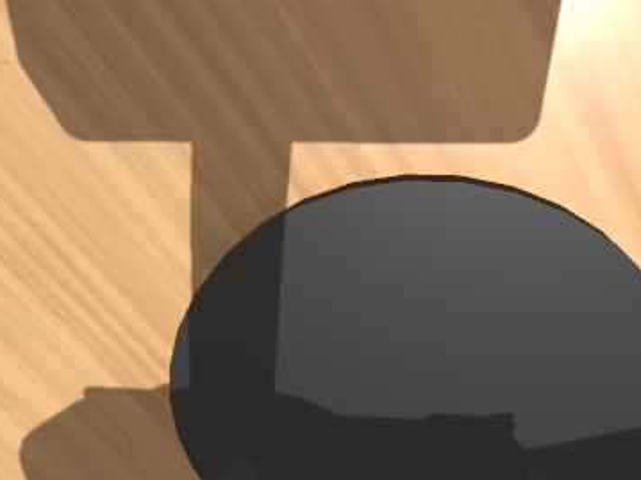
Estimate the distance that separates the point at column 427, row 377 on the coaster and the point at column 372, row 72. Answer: 56 millimeters
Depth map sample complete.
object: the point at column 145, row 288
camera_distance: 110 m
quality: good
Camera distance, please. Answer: 110 m can't be right. It looks like about 112 millimeters.
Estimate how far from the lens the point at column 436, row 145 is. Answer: 93 millimeters
